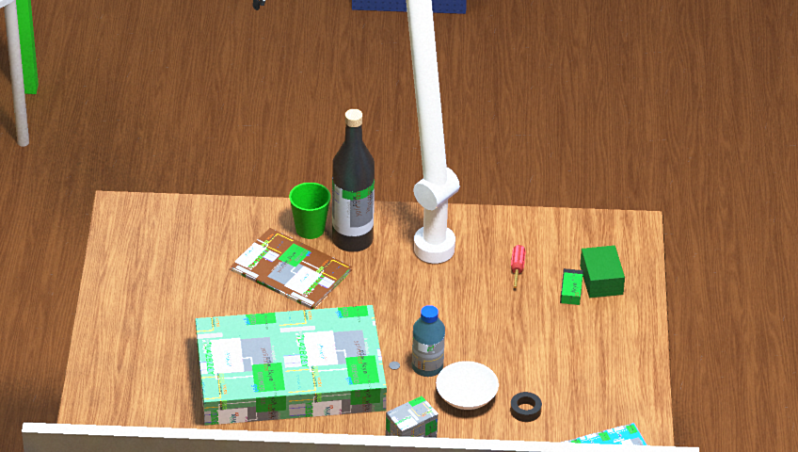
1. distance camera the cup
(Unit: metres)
5.18 metres
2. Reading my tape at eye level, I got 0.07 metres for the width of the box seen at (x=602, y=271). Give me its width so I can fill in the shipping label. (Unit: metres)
0.07 metres
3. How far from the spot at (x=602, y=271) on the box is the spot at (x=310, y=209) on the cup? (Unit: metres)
0.54 metres
